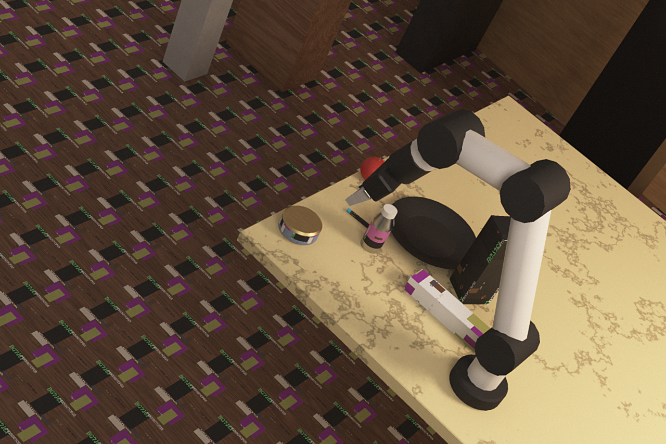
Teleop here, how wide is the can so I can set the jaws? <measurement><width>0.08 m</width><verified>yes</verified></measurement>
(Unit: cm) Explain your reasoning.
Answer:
Real size ≈ 8.0 cm (as stated)
So the width is 8.0 cm.
